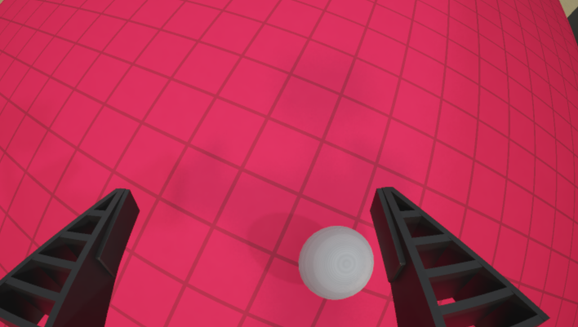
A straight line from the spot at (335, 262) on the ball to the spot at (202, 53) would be 18.6 cm long.
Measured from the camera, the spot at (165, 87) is 20.5 cm away.
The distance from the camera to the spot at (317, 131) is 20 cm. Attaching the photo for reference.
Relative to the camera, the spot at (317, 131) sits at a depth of 20 cm.
